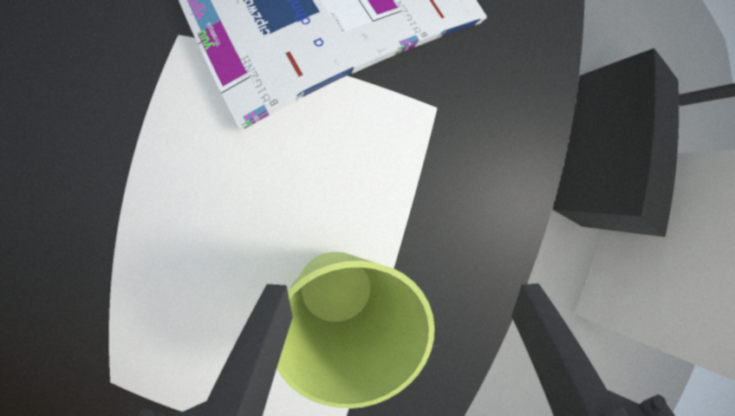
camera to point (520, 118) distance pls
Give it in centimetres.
Approx. 27 cm.
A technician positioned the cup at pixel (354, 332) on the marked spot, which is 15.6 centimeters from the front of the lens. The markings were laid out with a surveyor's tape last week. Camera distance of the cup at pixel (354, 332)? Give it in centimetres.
15.6 cm.
